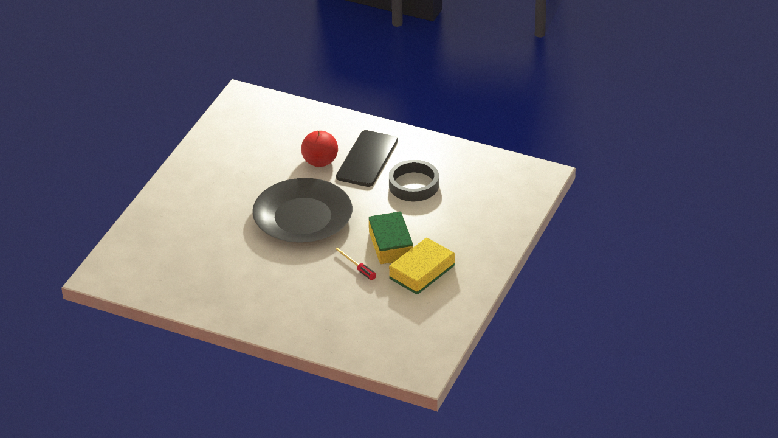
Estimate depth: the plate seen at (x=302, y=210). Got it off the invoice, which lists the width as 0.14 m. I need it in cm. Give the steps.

Physical size = 14.0 cm (from the question)
Opposite edges: (253, 209), (352, 209)
Apparent size = 352 - 253 = 99 px
Focal length ~ 2240 px
Depth = focal length * physical size / apparent size = 2240 * 14.0 / 99 = 316.8 cm
